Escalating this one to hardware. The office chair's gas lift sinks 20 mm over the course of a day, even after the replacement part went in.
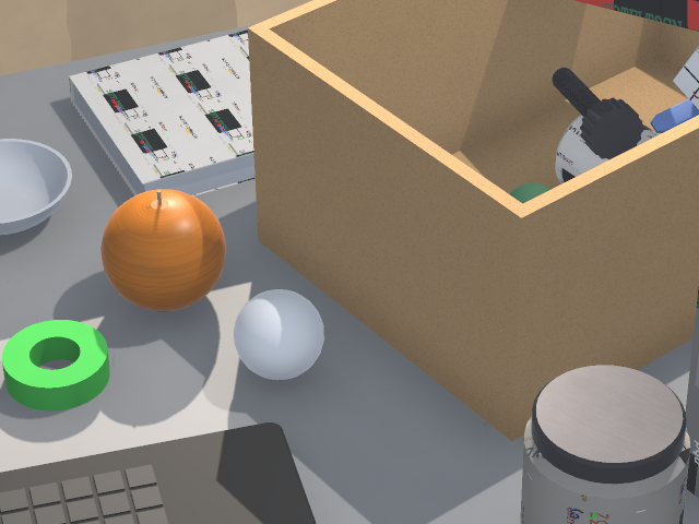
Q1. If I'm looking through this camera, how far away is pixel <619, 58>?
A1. approx. 1658 mm

